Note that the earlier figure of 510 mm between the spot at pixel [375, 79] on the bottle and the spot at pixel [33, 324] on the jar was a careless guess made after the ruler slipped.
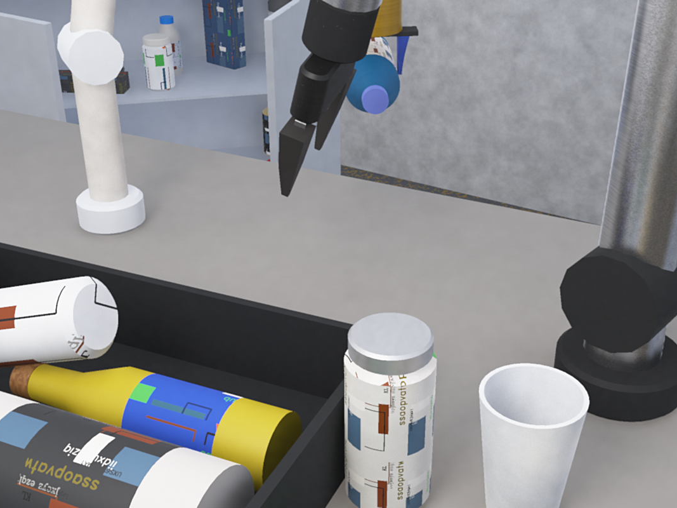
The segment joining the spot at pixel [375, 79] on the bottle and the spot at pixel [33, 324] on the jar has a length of 533 mm.
